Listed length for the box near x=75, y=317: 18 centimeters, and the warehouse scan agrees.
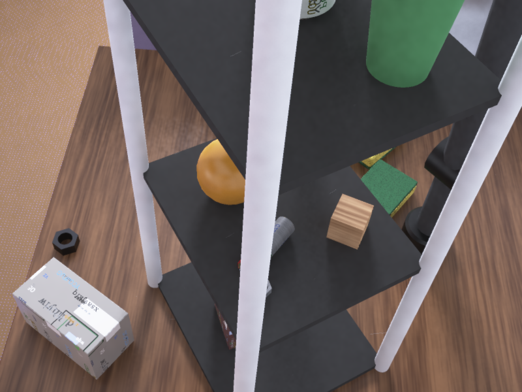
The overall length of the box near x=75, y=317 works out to 18 centimeters.
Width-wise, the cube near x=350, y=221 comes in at 4 centimeters.
